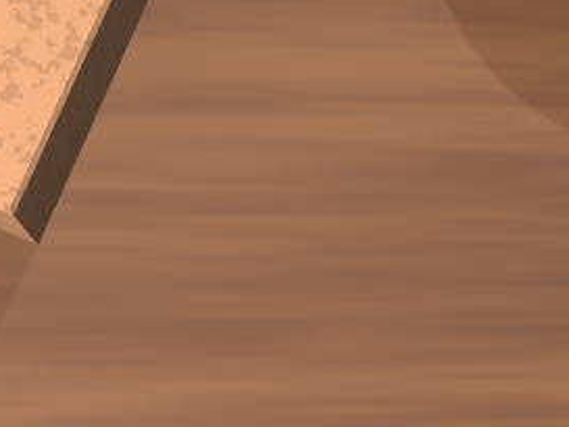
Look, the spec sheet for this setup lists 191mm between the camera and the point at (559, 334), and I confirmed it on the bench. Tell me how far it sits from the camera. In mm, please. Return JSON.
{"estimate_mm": 191}

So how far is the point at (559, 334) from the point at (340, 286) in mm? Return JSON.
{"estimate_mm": 49}

